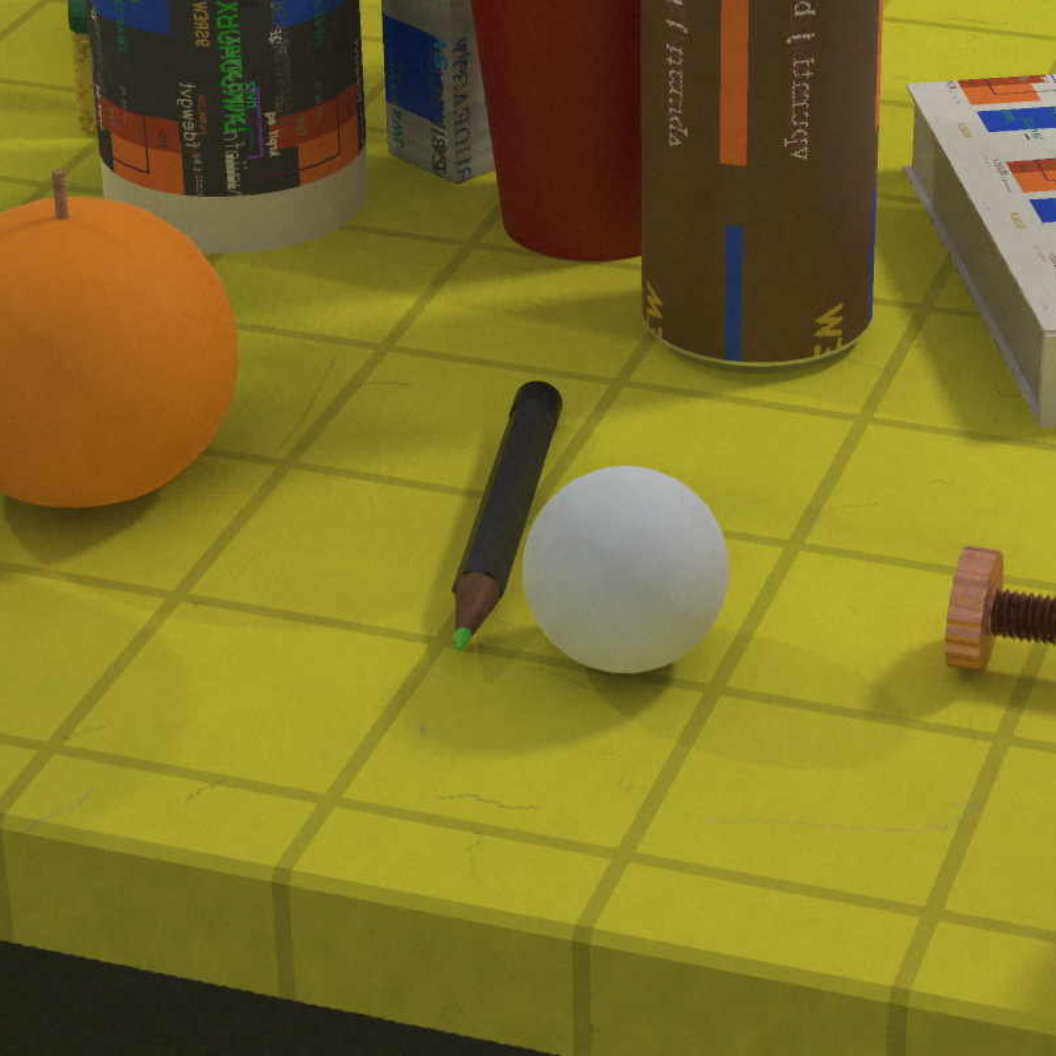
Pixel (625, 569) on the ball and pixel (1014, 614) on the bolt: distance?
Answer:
77 millimeters.
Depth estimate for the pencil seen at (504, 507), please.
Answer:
690 millimeters.
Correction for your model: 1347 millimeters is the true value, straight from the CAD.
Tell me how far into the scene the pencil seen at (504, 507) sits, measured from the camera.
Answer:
1347 millimeters.
